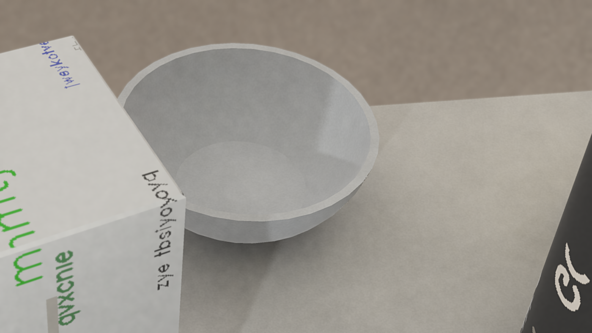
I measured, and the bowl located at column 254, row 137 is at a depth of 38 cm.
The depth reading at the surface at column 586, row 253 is 26 cm.
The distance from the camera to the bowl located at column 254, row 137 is 38 cm.
